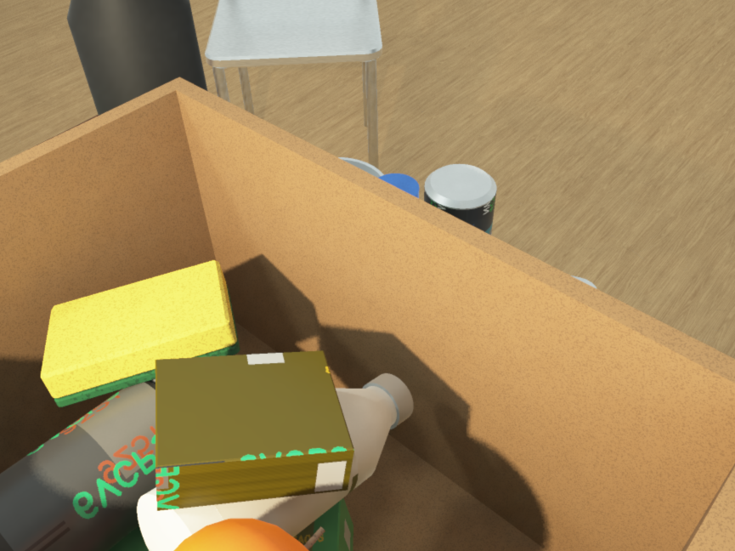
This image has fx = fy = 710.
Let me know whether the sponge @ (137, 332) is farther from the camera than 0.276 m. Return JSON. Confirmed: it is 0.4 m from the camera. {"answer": true}
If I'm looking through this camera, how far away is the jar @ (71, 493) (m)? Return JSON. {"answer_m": 0.355}
